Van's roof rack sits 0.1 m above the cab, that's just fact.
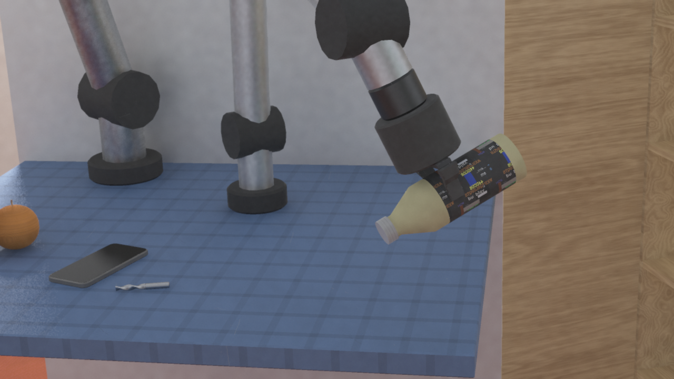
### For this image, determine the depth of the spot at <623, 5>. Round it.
Relative to the camera, the spot at <623, 5> sits at a depth of 2 m.

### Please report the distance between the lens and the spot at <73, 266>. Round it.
Seen from the camera, the spot at <73, 266> lies at a depth of 1.5 m.

